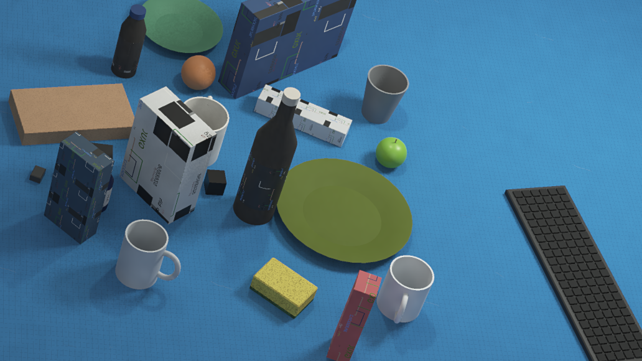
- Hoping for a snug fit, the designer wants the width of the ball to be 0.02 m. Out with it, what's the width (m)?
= 0.07
